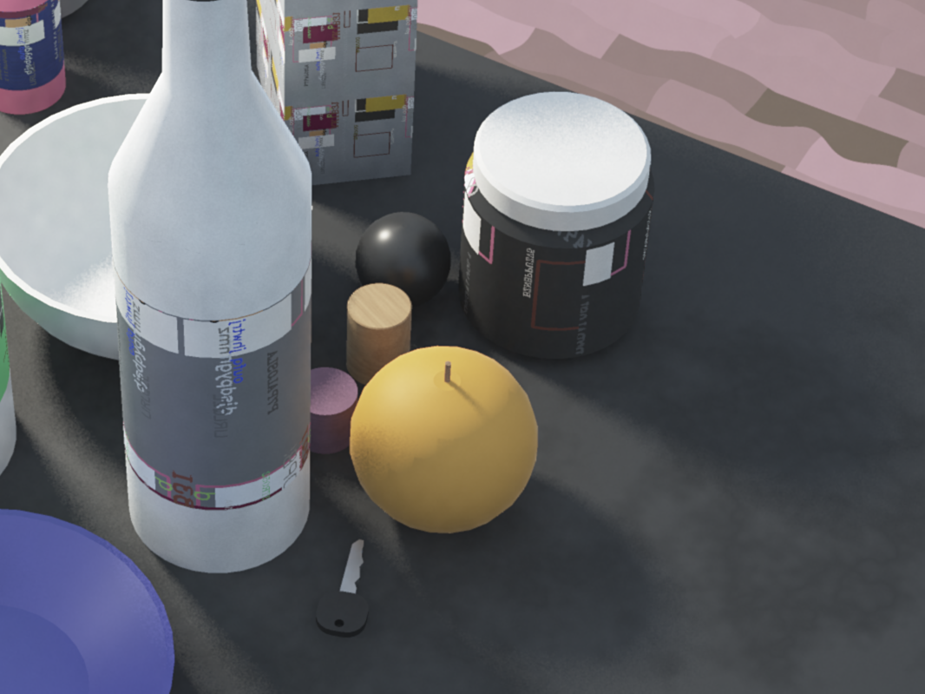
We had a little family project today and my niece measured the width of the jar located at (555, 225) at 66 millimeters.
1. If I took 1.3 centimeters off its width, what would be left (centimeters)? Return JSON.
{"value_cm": 5.3}
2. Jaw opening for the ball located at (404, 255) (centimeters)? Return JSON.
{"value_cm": 3.4}
